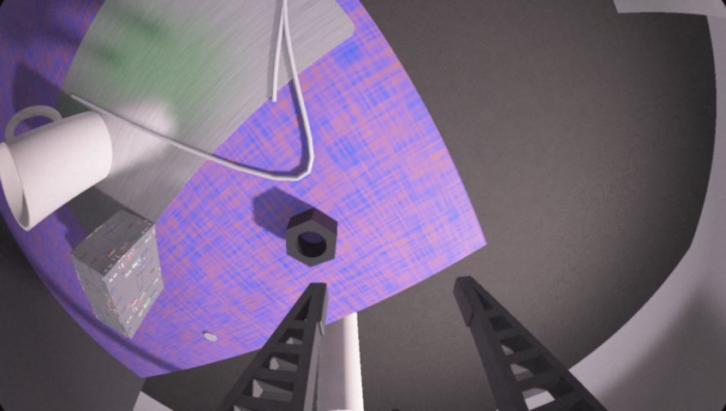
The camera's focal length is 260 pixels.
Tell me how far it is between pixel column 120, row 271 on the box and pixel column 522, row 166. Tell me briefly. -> Somewhere around 120.6 centimetres.
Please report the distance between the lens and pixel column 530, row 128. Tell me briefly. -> 86.4 centimetres.
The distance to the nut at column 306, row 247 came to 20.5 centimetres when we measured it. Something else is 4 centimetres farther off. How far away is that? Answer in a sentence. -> Going by the figure you gave, it's 24.5 centimetres.
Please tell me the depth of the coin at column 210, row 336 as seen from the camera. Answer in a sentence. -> The depth is 27.1 centimetres.
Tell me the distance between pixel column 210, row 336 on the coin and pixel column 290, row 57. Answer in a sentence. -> It comes to 33.9 centimetres.
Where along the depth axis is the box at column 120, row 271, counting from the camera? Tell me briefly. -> Depth: 14.2 centimetres.
